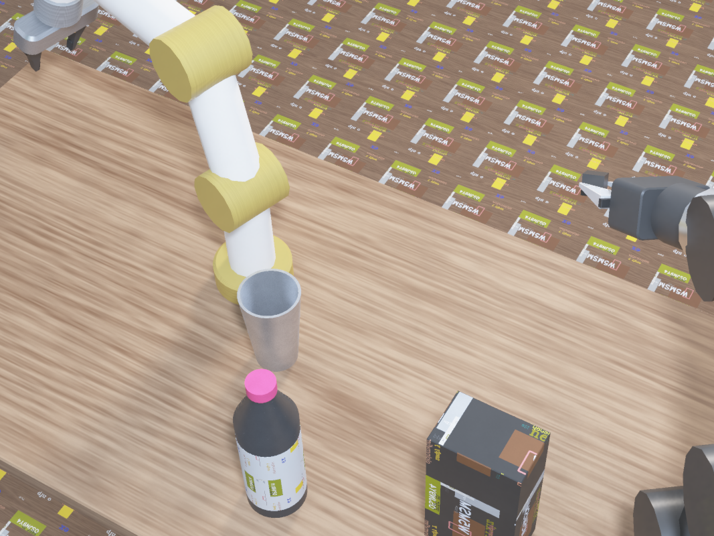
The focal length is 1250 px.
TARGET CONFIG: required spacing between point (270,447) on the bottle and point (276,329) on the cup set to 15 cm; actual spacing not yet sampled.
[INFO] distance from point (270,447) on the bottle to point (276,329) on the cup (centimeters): 18.6
